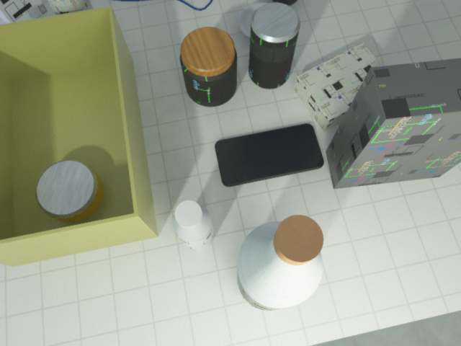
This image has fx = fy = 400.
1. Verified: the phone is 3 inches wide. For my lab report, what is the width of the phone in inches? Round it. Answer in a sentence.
The true width of the phone is 3 inches.
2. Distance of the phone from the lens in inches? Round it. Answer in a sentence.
The z-distance from the camera to the phone is 24 inches.
